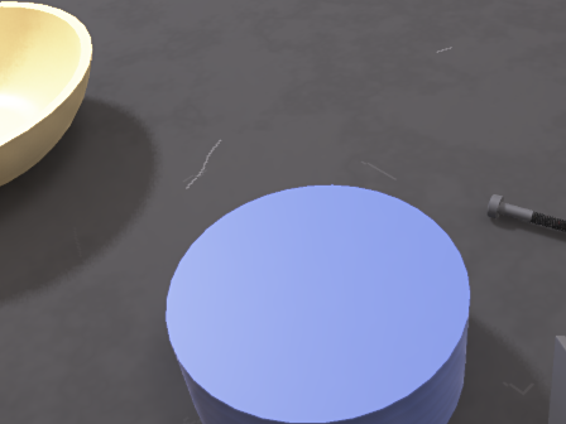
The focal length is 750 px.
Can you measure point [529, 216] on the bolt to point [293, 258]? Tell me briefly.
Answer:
Between point [529, 216] on the bolt and point [293, 258], the distance is 63 millimetres.
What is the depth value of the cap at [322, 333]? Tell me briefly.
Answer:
The depth of the cap at [322, 333] is 137 millimetres.
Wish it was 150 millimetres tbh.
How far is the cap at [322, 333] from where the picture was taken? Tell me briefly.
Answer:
Measured from the camera, the cap at [322, 333] is 137 millimetres away.
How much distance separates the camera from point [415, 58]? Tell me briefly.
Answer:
Measured from the camera, point [415, 58] is 238 millimetres away.
